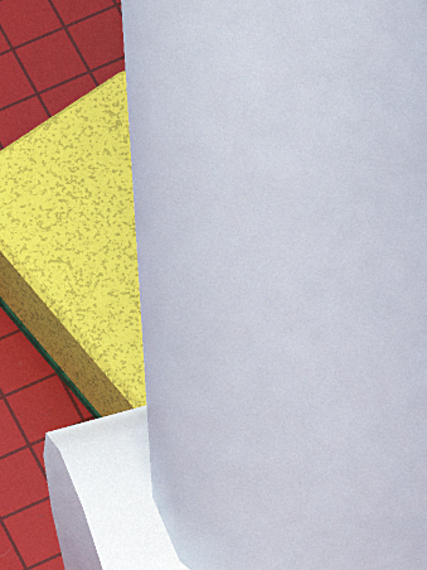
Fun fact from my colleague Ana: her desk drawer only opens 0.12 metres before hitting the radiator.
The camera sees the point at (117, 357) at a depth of 1.13 metres.
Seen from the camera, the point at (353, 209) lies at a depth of 0.773 metres.
